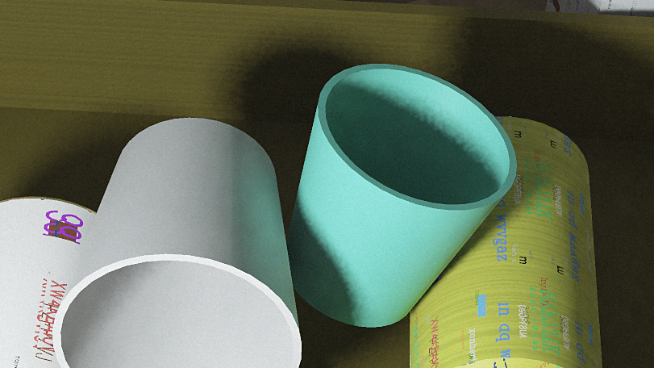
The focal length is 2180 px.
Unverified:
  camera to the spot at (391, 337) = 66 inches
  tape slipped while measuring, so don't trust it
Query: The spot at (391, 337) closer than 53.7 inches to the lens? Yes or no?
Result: yes
